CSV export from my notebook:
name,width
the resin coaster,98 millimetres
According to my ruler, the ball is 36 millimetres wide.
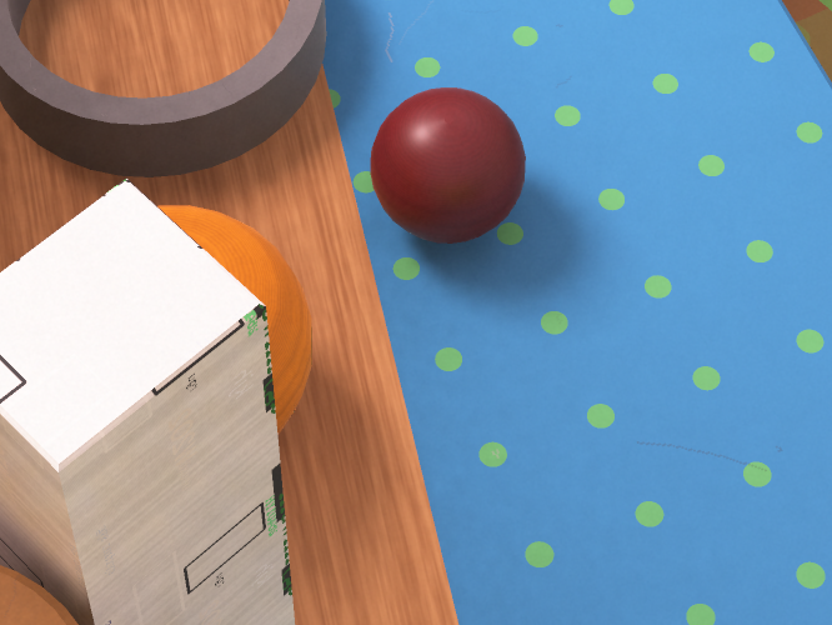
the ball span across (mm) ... 36
